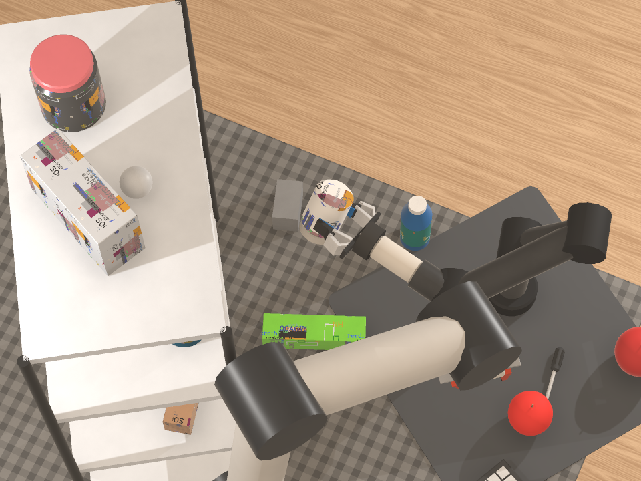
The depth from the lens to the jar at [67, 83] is 2.25 m.
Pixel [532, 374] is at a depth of 2.93 m.
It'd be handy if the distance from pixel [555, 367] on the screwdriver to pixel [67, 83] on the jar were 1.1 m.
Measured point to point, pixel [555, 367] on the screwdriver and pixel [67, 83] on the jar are 1.06 m apart.
